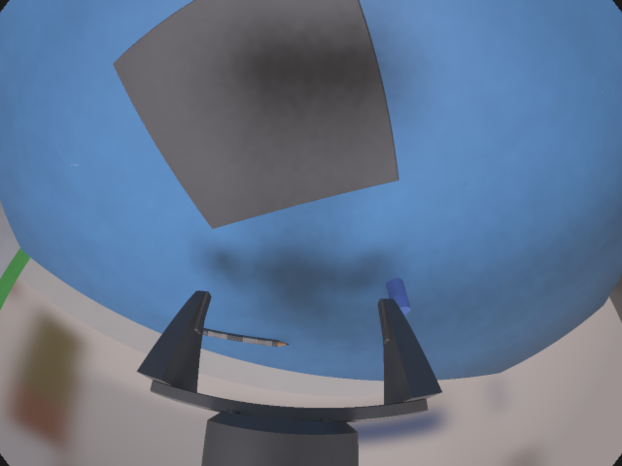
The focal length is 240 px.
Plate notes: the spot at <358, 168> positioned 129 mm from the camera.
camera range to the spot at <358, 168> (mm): 129
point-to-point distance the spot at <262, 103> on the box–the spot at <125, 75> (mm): 86
